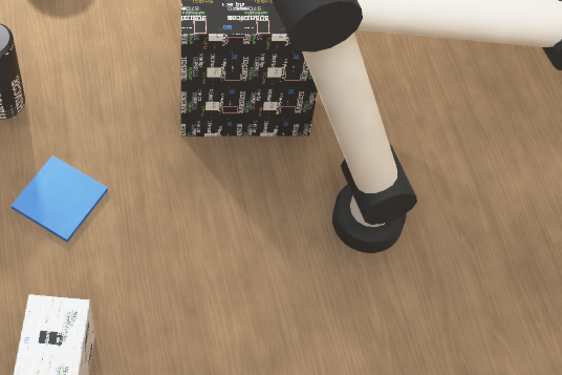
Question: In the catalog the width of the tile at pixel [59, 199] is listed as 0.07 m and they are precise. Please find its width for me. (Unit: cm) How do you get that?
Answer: Real size = 7.0 cm (as stated)
No estimate is needed, so the answer is 7.0 cm.
